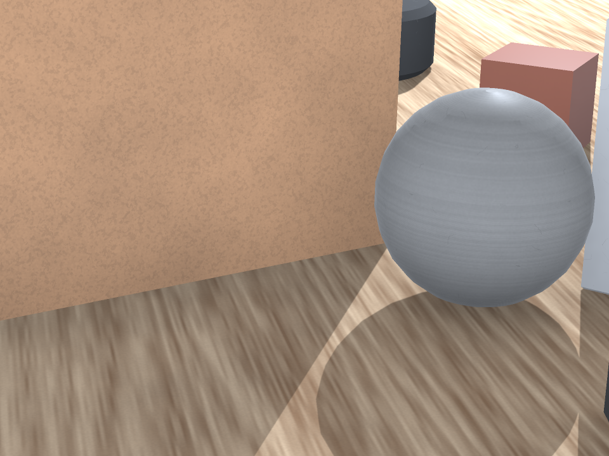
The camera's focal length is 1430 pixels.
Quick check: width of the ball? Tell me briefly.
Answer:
It's about 6.5 centimetres across.
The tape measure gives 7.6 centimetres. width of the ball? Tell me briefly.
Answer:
7.6 centimetres wide.
